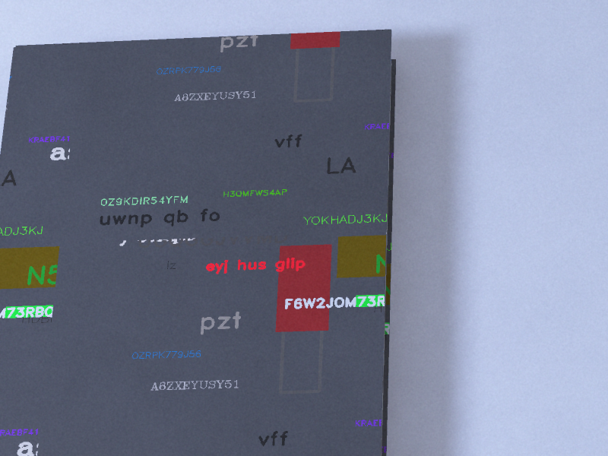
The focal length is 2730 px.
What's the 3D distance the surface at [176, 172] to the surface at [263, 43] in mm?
About 62 millimetres apart.
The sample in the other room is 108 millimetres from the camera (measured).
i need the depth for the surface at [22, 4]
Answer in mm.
It's roughly 1029 millimetres from the lens.
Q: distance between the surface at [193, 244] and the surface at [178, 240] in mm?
~6 millimetres
